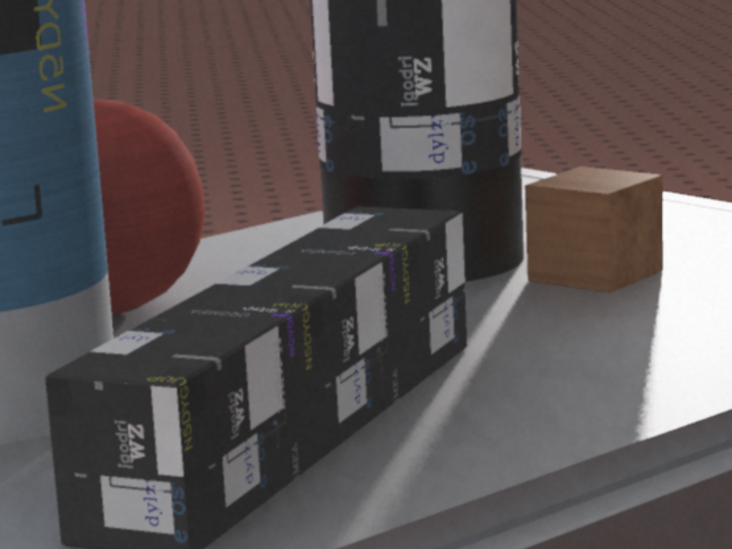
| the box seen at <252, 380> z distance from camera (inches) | 23 |
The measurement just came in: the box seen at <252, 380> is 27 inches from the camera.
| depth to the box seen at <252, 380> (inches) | 27 |
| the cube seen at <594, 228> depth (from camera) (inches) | 37 |
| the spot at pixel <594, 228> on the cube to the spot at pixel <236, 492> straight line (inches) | 12 |
